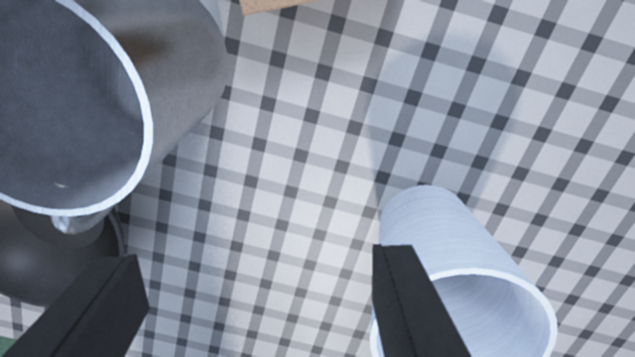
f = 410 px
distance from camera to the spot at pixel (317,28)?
approx. 0.242 metres
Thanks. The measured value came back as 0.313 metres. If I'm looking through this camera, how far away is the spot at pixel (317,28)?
0.313 metres
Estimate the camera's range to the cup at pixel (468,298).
approx. 0.337 metres
